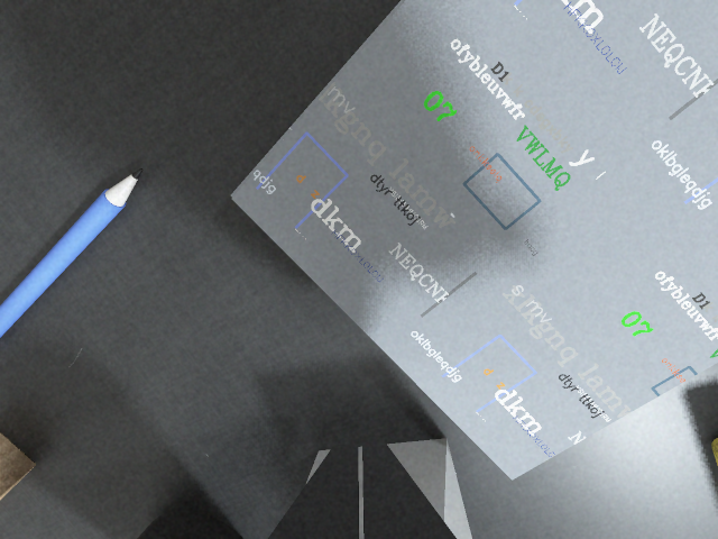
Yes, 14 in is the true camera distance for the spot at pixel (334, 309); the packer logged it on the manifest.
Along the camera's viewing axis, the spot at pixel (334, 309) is 14 in out.
